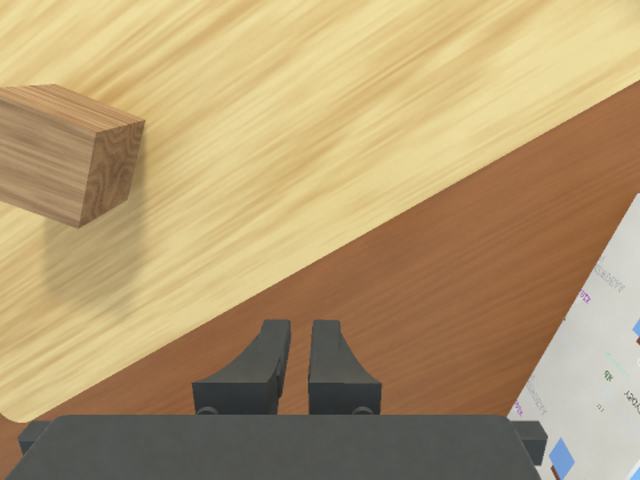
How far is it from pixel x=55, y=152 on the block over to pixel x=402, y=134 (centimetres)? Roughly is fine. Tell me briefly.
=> Estimated: 12 cm.
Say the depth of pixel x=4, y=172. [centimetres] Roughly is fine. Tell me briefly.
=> It's roughly 15 cm from the lens.
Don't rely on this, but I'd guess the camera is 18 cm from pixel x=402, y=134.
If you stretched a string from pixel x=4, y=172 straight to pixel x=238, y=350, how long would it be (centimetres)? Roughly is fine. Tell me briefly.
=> Estimated: 12 cm.
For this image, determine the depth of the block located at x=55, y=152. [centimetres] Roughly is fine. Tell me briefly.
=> Estimated at 15 cm.
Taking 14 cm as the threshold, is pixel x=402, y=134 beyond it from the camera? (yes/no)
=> Yes.
